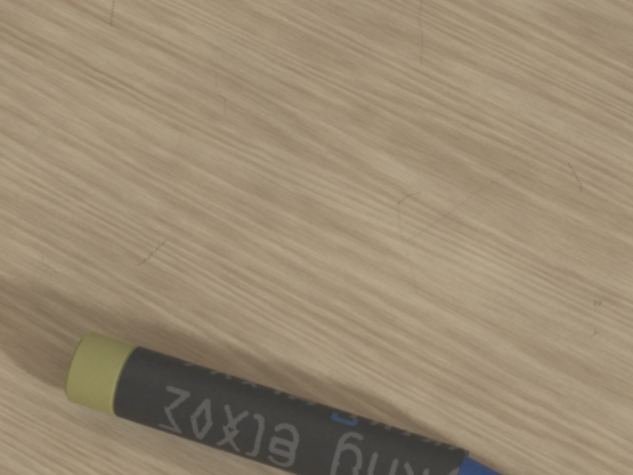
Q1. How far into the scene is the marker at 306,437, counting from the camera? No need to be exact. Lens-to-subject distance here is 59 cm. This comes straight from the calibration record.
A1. 59 cm

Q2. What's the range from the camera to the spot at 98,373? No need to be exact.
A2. 60 cm

